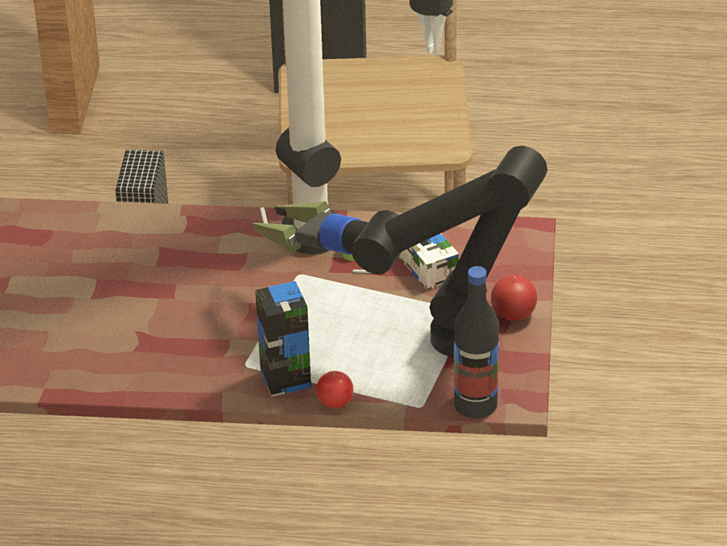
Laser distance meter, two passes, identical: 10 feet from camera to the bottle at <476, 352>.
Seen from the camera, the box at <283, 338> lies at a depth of 10 feet.
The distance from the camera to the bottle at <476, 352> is 10 feet.
